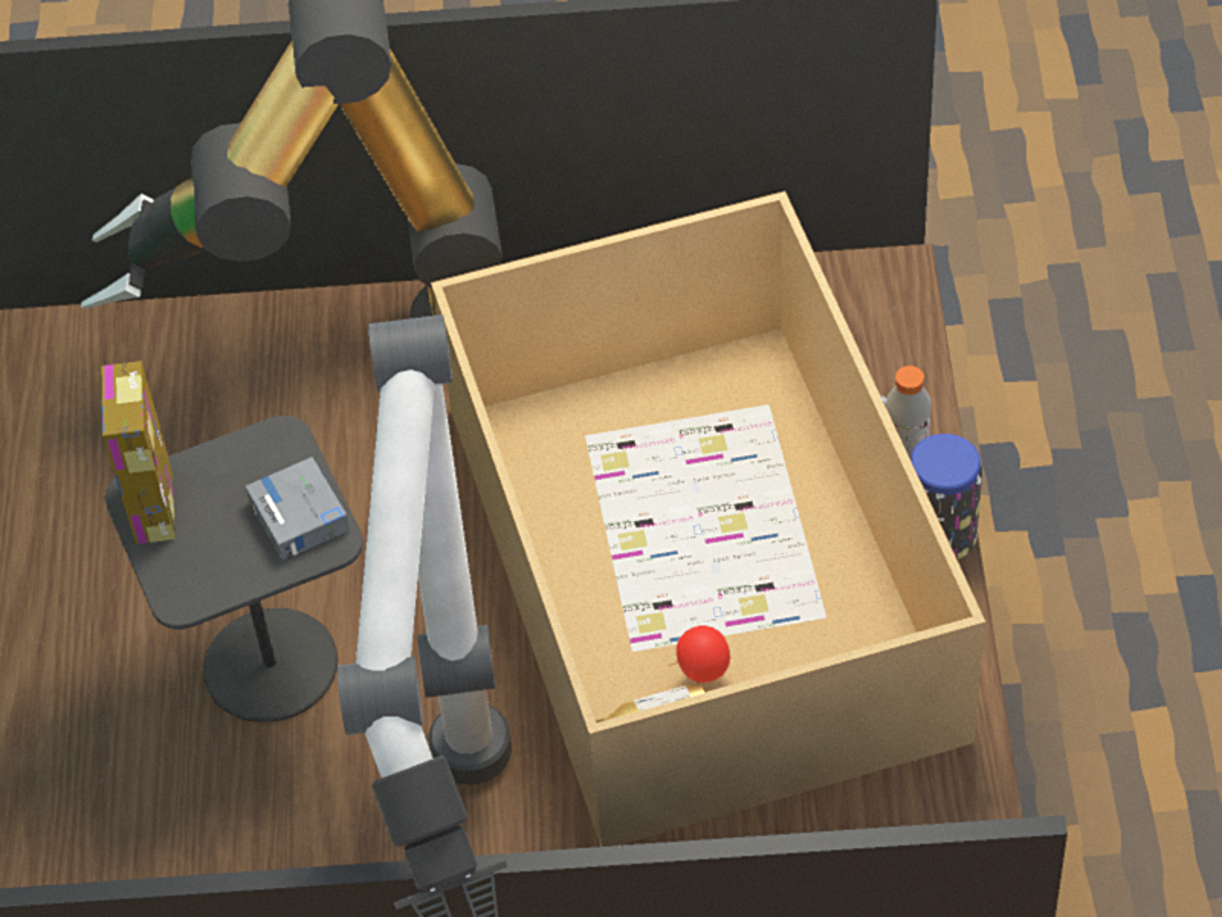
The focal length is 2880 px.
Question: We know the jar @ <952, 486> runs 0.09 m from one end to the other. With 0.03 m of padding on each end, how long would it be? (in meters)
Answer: 0.15 m

